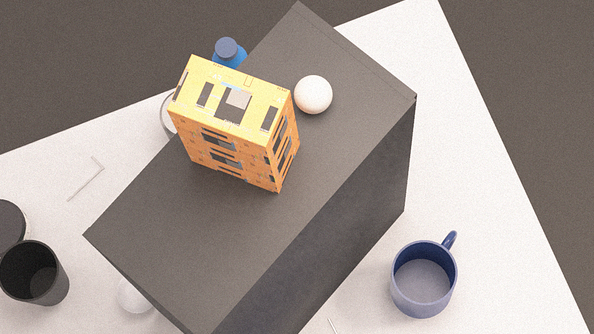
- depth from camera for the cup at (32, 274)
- 1.8 meters.
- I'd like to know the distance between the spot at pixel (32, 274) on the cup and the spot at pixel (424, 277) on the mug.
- 0.5 meters
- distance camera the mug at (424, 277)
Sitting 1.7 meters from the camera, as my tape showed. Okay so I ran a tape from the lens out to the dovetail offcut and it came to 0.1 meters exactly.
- 1.7 meters.
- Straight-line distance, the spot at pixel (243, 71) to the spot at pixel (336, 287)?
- I get 0.5 meters.
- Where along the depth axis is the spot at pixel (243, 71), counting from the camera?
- The camera is 1.3 meters from the spot at pixel (243, 71).
